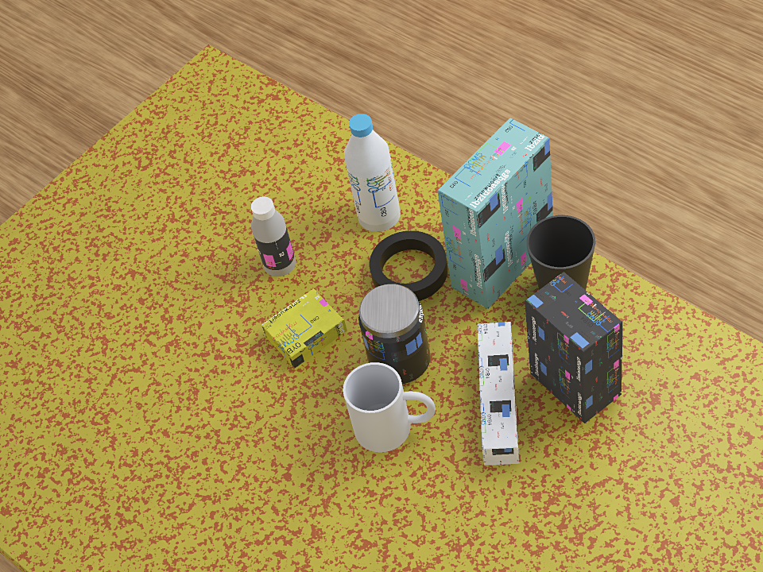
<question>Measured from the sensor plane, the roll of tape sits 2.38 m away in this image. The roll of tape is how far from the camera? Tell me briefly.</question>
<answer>According to the information above, 2.38 m.</answer>
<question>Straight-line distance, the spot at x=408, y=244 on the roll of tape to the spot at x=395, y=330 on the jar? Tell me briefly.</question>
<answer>0.3 m</answer>
